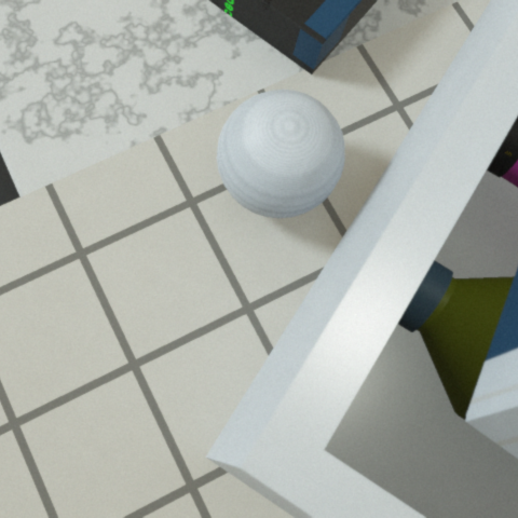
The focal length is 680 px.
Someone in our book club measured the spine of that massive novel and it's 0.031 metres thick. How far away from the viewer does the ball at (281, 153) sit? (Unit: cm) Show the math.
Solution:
True size ≈ 5.4 cm
Opposite edges: (217, 153), (344, 153)
Apparent size = 344 - 217 = 127 px
Distance = focal length · true size / apparent size = 680 · 5.4 / 127 = 28.9 cm
